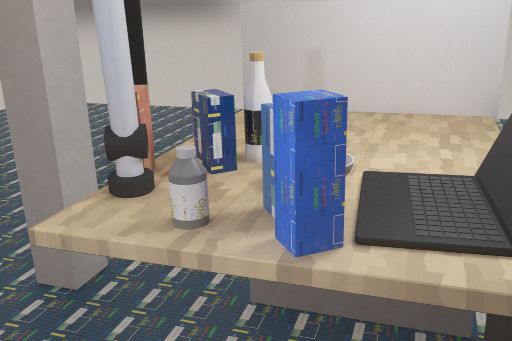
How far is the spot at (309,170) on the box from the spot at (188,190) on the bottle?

20.1 centimeters

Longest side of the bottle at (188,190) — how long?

I make the bottle at (188,190) about 12.7 centimeters.

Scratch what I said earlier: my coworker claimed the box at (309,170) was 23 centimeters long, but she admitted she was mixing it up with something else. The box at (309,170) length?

21.7 centimeters or so.

